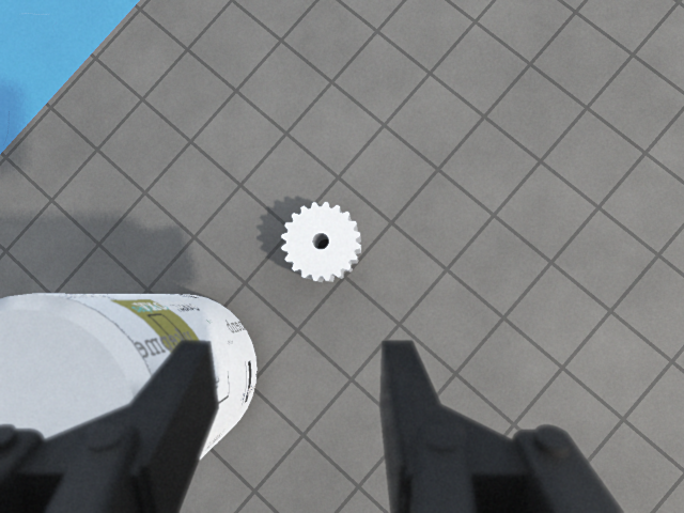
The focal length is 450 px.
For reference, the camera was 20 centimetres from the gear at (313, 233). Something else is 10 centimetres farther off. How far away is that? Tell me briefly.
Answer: That would be 30 centimetres.
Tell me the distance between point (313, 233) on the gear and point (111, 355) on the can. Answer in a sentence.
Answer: The segment joining point (313, 233) on the gear and point (111, 355) on the can has a length of 10.3 centimetres.
